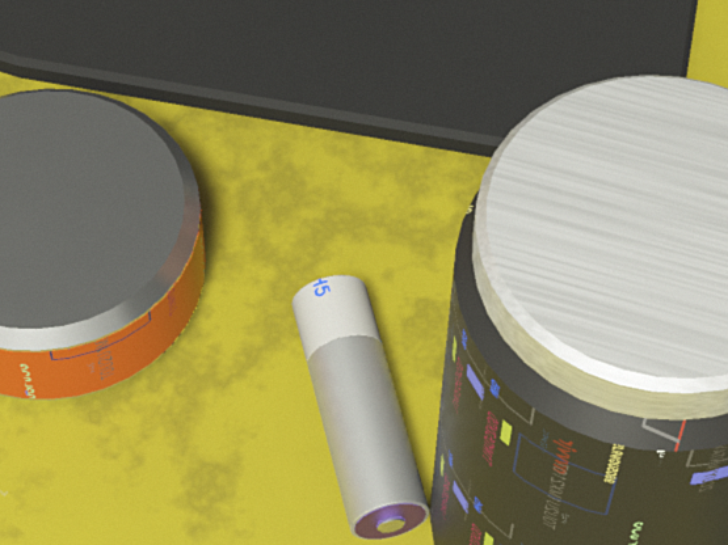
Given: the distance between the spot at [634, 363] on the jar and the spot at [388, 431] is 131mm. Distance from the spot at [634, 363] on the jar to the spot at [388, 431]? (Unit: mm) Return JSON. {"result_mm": 131}
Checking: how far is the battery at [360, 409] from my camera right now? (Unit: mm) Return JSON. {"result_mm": 491}
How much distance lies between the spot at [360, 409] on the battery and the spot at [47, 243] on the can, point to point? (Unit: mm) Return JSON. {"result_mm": 87}
